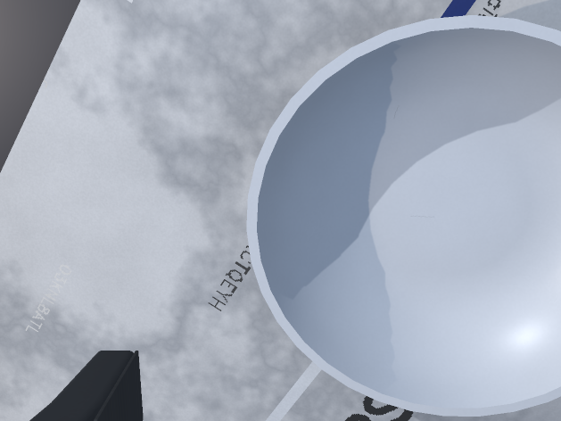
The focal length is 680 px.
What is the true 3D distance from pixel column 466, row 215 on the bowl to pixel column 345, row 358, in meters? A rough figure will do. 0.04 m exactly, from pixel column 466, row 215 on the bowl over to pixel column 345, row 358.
0.04
